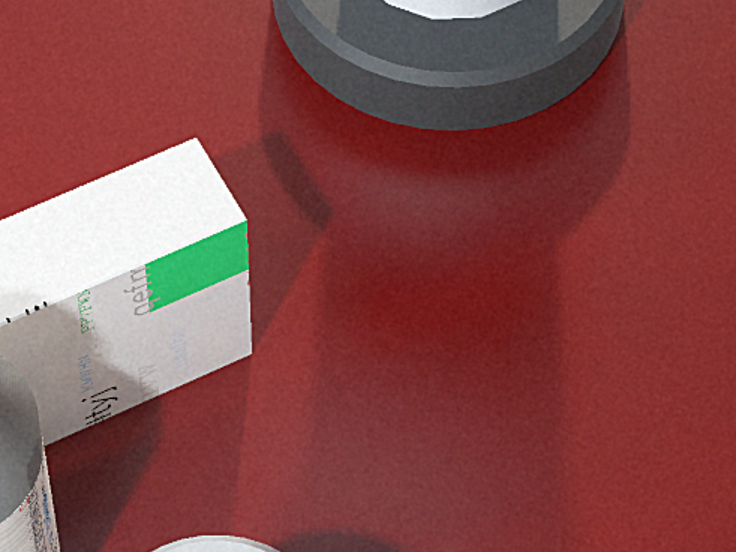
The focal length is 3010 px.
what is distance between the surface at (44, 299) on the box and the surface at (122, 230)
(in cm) 3.7
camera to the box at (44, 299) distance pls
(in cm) 98.9
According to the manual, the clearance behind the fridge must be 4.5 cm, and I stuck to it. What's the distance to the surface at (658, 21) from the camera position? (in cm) 116.5
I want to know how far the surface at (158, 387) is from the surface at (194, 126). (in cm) 11.9
